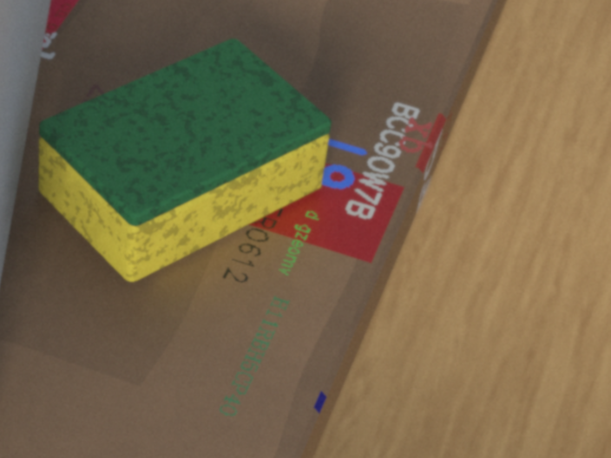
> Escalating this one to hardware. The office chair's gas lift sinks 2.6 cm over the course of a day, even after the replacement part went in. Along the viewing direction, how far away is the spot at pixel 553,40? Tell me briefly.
Somewhere near 224.6 cm.
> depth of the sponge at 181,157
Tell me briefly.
I'd estimate 61.1 cm.
